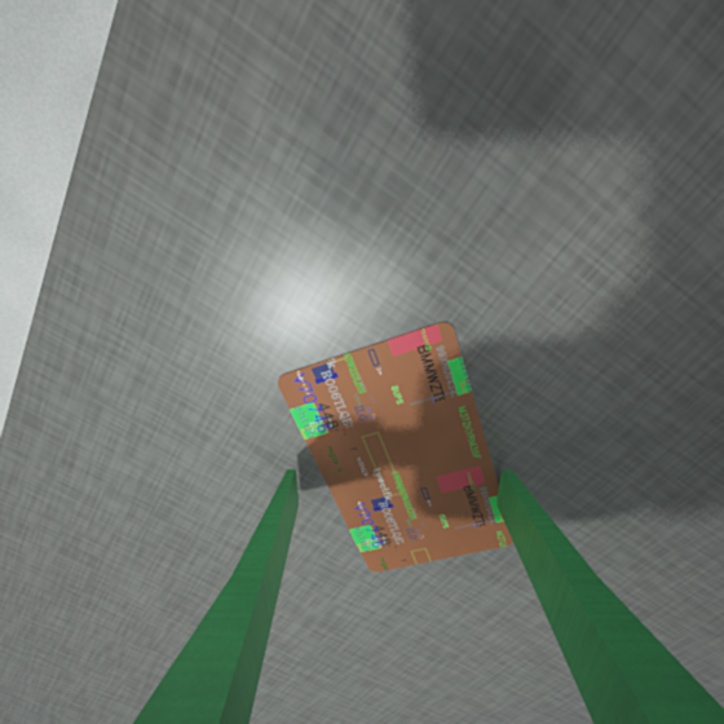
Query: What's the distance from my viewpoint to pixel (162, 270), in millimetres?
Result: About 95mm
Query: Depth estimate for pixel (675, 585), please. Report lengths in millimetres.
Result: About 125mm
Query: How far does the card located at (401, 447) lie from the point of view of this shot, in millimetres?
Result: About 110mm
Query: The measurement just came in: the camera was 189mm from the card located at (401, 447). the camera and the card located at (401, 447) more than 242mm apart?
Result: No
